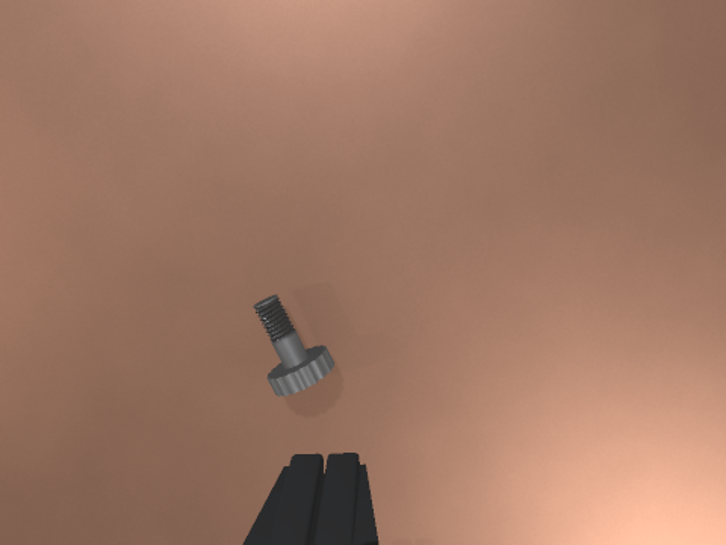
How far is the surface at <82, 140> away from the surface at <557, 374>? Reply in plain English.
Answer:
Going straight from the surface at <82, 140> to the surface at <557, 374> covers 157 millimetres.
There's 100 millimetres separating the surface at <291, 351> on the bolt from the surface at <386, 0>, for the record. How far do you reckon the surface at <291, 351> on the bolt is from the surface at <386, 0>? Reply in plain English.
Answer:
The direct distance between the surface at <291, 351> on the bolt and the surface at <386, 0> works out to 100 millimetres.
